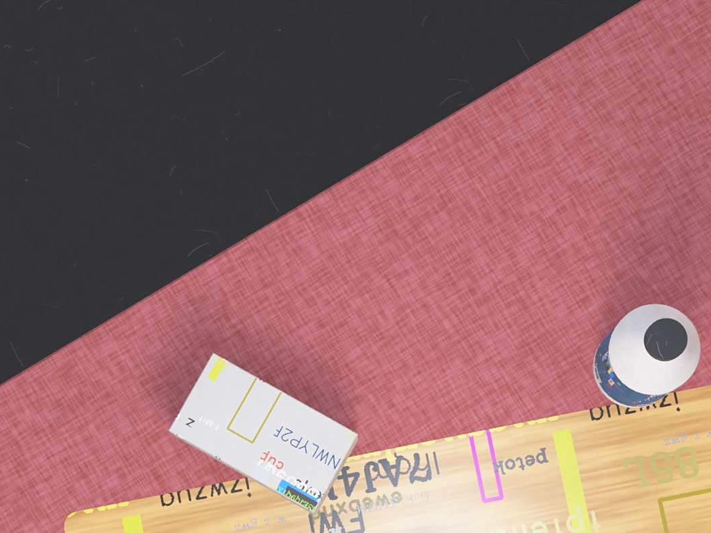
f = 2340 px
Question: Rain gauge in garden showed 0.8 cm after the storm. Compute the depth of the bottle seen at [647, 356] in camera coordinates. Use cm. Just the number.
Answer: 170

